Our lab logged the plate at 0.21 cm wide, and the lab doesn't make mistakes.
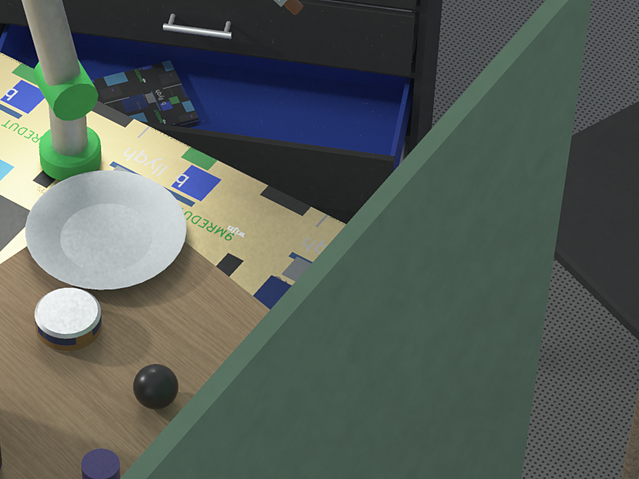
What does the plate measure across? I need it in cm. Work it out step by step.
0.21 cm can't be right, so I'll go by the picture.
Distance ~ 323.4 cm
Endpoints: (25, 229), (186, 229)
Size in the image = 186 - 25 = 161 px
Focal length ~ 2450 px
Actual size = distance * size in the image / focal length = 323.4 * 161 / 2450 = 21.3 cm
